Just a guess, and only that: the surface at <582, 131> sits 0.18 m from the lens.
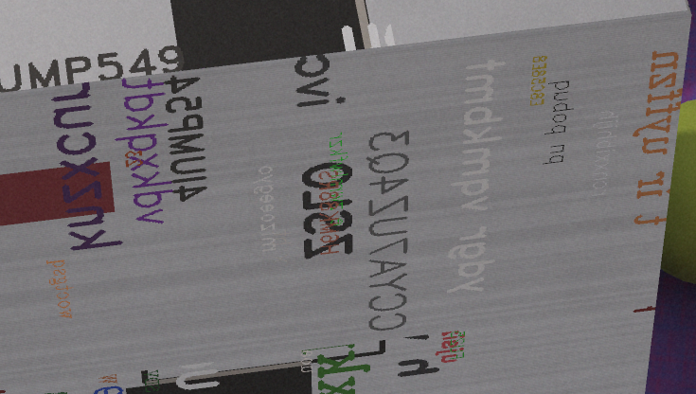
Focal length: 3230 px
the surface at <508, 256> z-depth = 0.79 m
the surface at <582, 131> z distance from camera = 0.755 m
